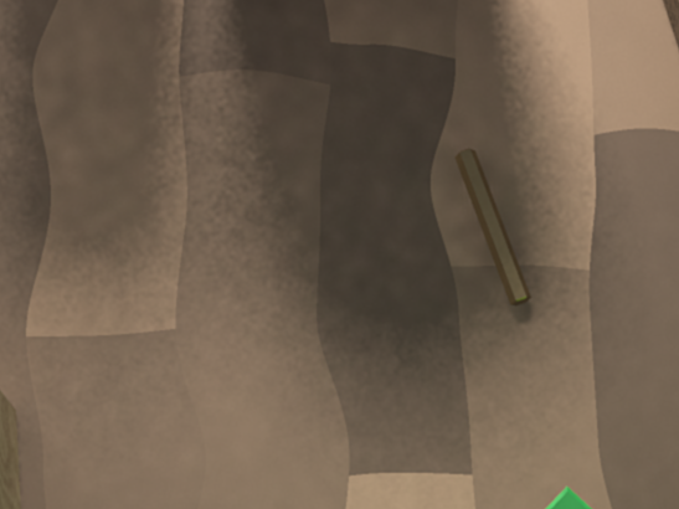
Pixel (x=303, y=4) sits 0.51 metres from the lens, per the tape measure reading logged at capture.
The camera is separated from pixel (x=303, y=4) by 0.51 metres.
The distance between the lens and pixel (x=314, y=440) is 0.477 metres.
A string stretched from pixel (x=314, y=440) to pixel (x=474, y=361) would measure 0.039 metres.
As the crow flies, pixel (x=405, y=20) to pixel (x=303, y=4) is 0.024 metres.
